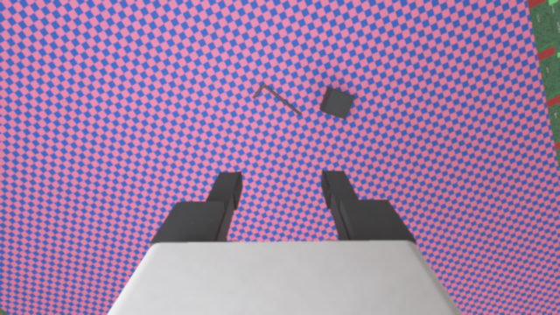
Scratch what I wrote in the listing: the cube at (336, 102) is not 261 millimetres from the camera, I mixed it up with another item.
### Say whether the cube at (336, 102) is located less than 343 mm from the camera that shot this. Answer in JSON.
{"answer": false}

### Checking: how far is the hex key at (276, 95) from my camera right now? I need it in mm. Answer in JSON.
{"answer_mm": 450}

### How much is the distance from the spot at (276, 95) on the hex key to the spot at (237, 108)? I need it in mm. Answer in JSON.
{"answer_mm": 67}

